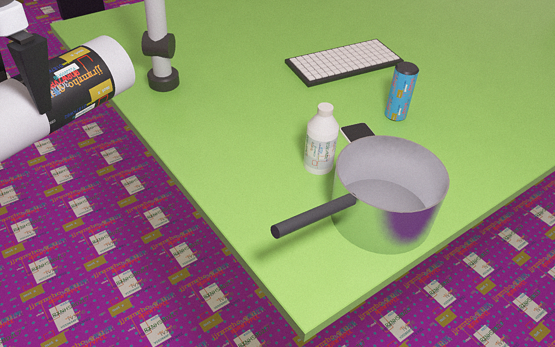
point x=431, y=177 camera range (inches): 37
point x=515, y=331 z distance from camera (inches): 69
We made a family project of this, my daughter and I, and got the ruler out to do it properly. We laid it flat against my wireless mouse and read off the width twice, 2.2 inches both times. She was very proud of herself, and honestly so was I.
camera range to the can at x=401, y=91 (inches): 44
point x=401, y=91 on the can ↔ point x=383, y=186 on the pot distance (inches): 10
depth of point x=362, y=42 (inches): 56
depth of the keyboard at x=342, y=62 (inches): 52
